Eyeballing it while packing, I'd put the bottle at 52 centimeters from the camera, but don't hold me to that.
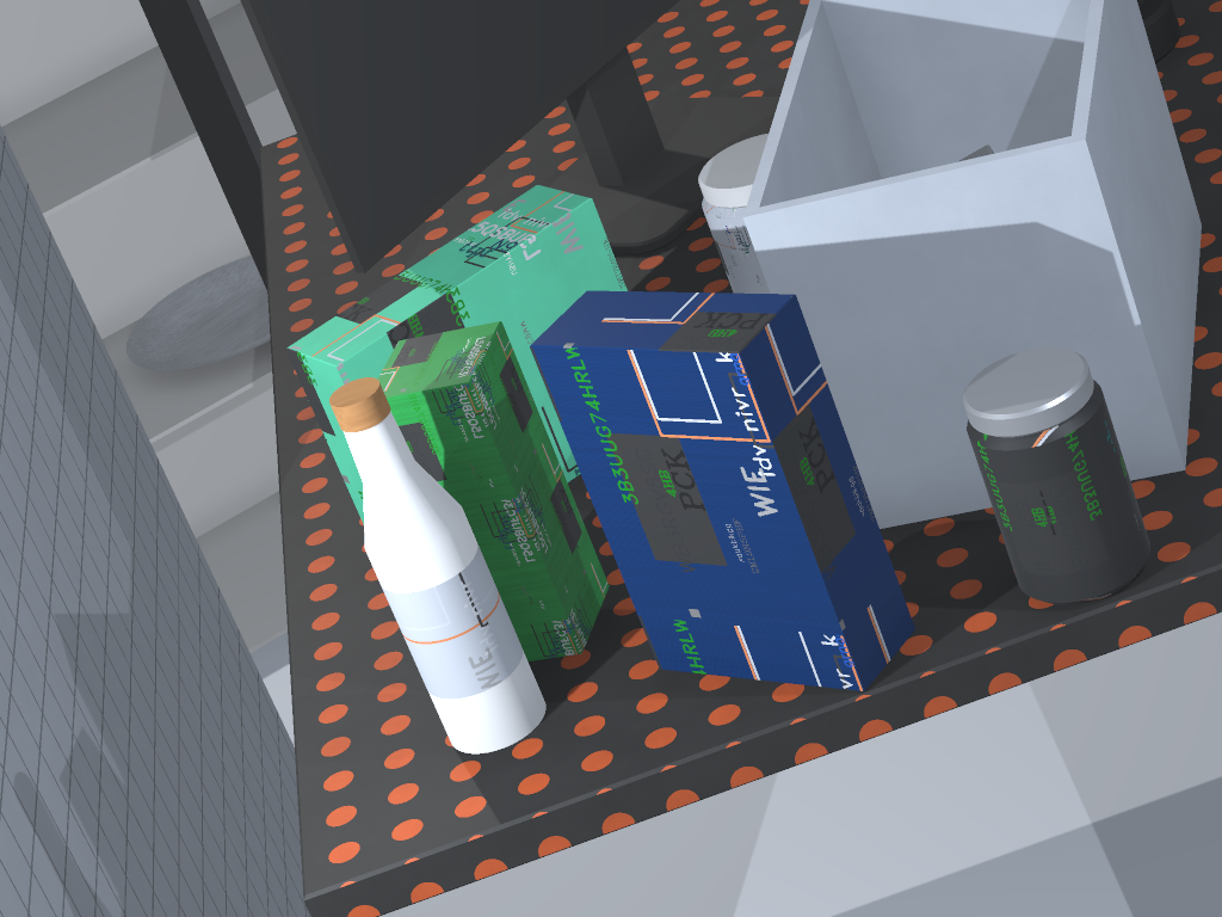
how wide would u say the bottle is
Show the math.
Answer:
Distance from the camera ≈ 188.9 cm
Edge pixels: (380, 585), (477, 543)
Span in pixels = sqrt((477 - 380)^2 + (585 - 543)^2) = 106 px
Focal length ≈ 3350 px
True span = distance from the camera * span in pixels / focal length = 188.9 * 106 / 3350 = 6.0 cm
